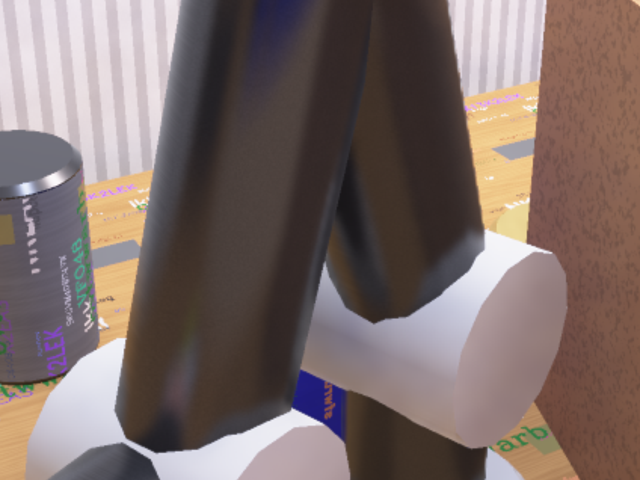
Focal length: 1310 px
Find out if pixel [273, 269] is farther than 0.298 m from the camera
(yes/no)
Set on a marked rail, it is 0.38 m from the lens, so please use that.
yes

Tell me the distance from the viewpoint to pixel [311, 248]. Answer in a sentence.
The range from the camera to pixel [311, 248] is 0.386 m.

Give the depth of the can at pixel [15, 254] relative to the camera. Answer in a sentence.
Relative to the camera, the can at pixel [15, 254] sits at a depth of 0.612 m.

